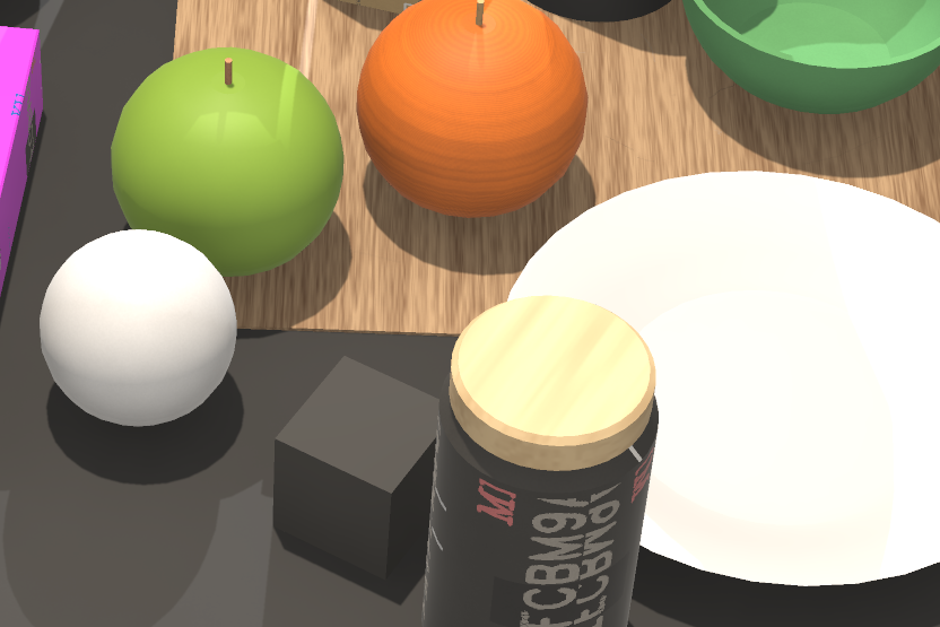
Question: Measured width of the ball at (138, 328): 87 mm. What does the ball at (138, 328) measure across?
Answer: 87 mm

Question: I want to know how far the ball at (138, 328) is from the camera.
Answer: approximately 1437 mm

